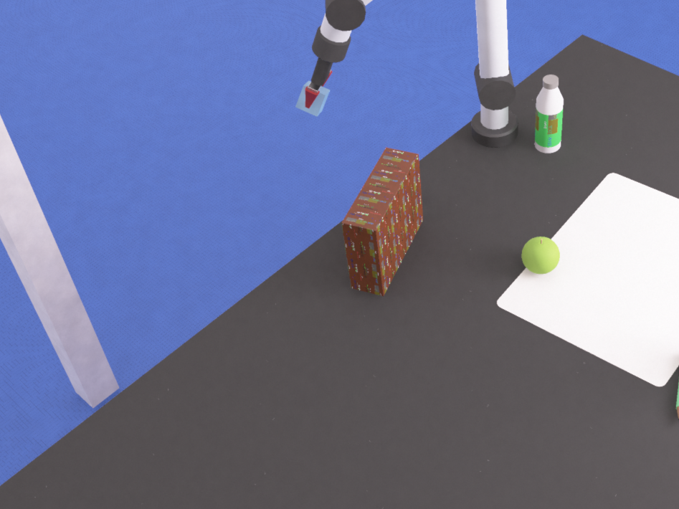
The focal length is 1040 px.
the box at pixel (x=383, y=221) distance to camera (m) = 1.79
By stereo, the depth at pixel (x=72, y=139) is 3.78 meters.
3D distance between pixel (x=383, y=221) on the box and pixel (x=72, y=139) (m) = 2.27
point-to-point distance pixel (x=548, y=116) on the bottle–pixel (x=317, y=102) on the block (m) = 0.46
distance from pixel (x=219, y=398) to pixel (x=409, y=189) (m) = 0.5
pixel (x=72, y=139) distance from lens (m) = 3.78
